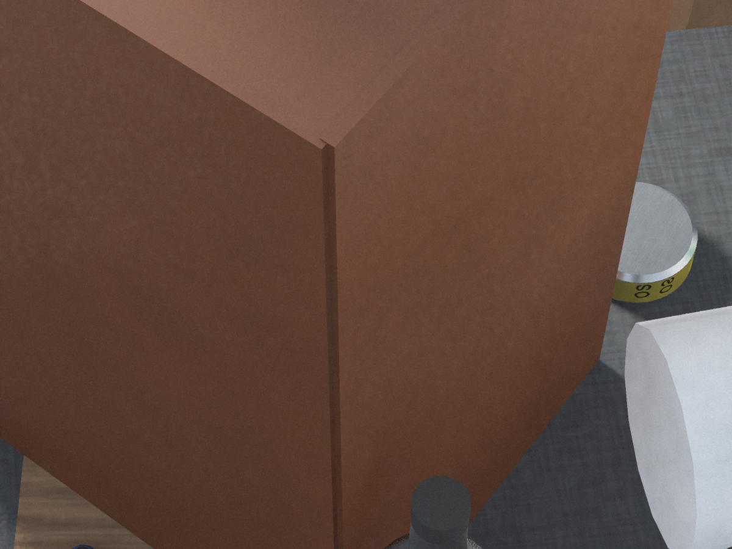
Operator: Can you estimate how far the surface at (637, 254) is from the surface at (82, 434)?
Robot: 0.41 m
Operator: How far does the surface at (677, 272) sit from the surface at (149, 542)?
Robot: 0.41 m
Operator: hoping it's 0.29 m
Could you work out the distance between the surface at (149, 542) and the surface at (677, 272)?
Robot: 0.41 m
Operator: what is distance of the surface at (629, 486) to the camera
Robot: 1.33 m
